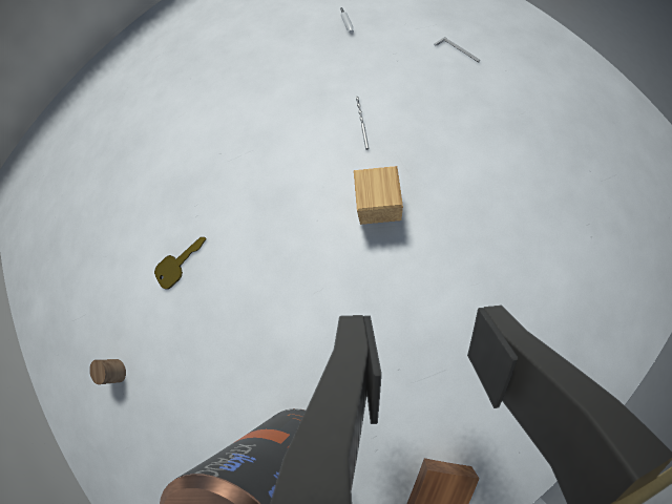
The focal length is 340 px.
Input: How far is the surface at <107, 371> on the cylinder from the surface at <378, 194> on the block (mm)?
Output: 257
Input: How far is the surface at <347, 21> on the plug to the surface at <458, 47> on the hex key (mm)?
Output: 117
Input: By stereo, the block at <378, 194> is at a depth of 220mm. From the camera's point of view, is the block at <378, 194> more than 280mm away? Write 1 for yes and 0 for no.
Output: 0
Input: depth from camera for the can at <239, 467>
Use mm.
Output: 109
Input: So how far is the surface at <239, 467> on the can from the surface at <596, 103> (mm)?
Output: 405
